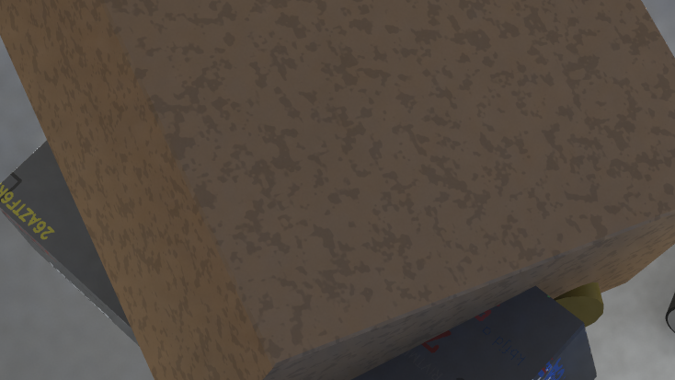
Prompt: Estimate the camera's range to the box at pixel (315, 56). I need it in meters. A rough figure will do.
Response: Approx. 0.45 m

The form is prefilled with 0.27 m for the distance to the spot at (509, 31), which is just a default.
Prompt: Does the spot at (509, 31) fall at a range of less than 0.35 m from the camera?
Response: No

